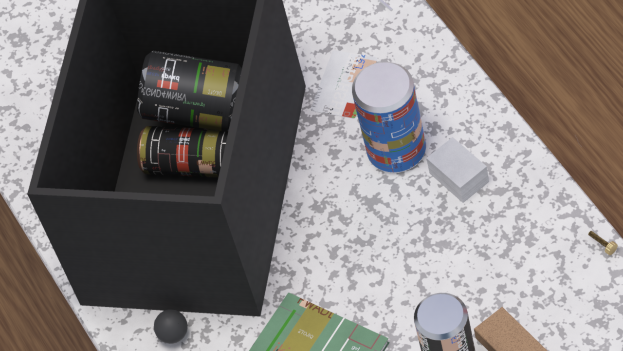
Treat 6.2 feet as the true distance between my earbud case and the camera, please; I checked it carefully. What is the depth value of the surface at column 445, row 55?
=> about 8.3 feet
